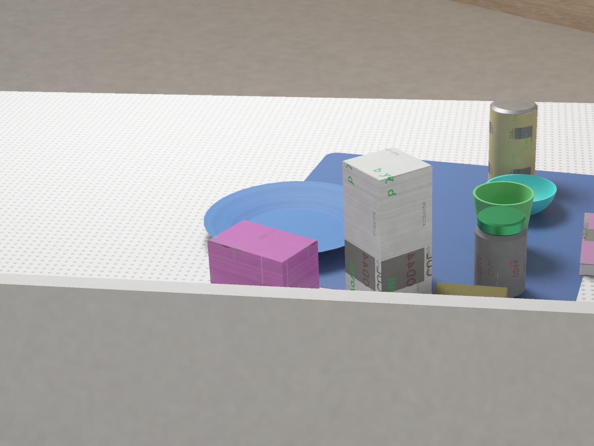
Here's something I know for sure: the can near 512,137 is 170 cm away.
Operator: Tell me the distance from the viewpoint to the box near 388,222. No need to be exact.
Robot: 135 cm
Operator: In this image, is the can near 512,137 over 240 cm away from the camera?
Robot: no
